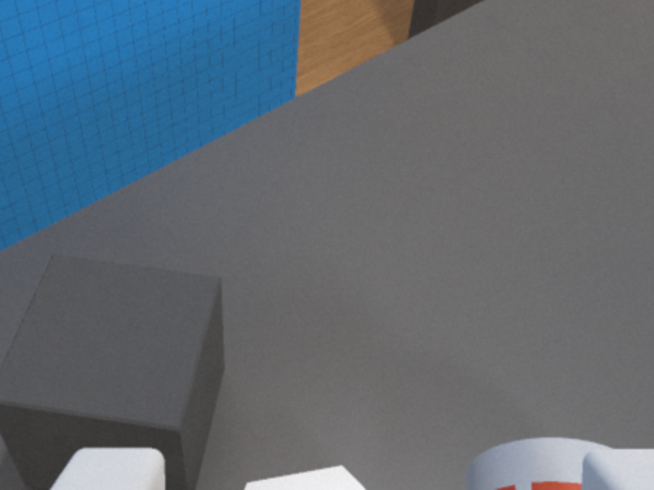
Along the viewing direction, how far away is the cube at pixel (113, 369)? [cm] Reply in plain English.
The distance between the lens and the cube at pixel (113, 369) is 14.6 centimeters.
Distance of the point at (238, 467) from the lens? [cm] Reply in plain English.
In camera coordinates, the point at (238, 467) has a depth of 17.3 centimeters.
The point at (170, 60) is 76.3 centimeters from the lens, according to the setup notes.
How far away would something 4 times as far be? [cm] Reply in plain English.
That comes to 305.2 centimeters.
